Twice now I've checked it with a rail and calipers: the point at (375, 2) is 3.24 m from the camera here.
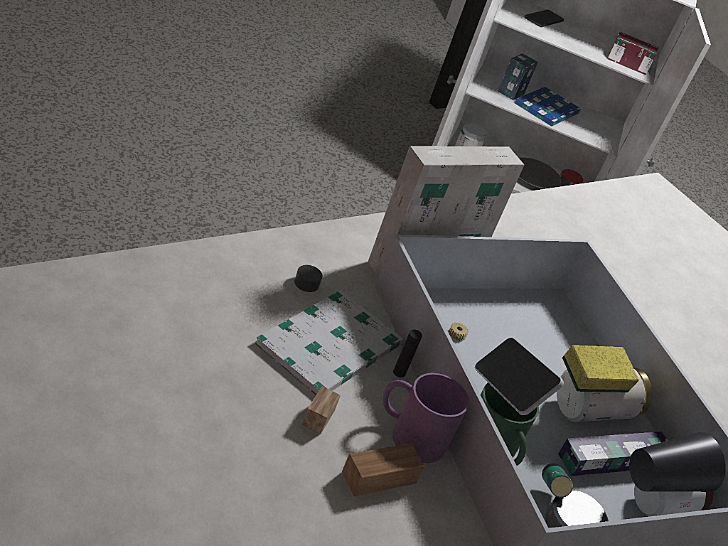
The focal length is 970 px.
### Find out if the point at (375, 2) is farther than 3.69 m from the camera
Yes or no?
no

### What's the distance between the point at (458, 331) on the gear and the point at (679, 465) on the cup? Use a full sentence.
The segment joining the point at (458, 331) on the gear and the point at (679, 465) on the cup has a length of 0.33 m.

